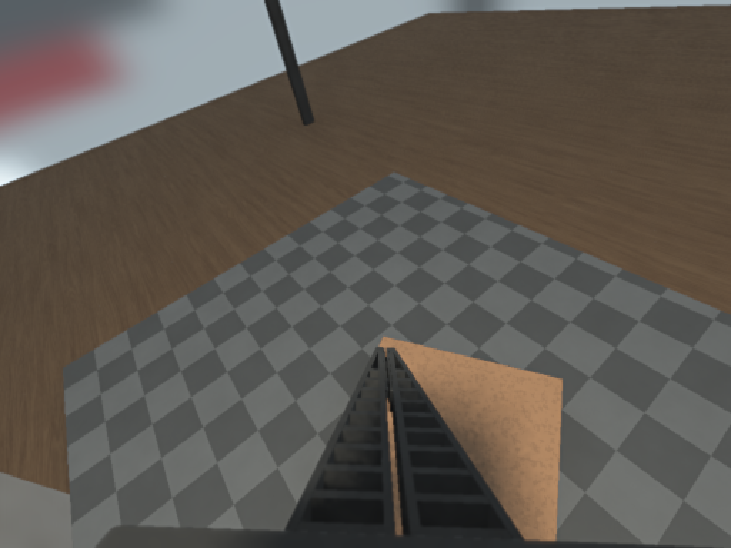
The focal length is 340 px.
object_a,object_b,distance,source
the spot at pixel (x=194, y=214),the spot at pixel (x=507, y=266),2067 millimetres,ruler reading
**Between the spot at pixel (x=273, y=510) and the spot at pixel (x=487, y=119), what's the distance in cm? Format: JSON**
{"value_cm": 245.6}

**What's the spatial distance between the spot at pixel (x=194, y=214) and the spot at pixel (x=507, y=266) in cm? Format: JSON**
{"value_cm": 206.7}

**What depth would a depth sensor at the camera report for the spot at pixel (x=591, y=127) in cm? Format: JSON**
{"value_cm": 192.4}

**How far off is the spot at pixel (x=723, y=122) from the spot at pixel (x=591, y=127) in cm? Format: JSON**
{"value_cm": 56.5}

